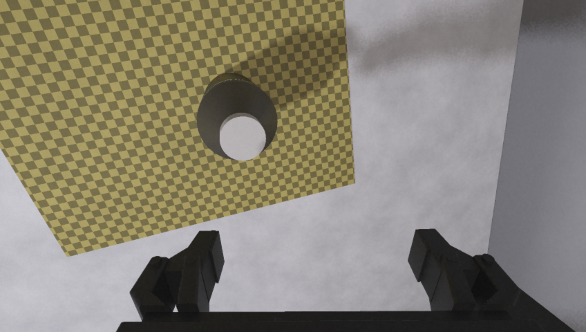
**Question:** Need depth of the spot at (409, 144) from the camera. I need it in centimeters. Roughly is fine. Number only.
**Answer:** 41

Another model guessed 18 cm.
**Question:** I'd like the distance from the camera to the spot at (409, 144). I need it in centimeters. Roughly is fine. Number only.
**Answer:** 41

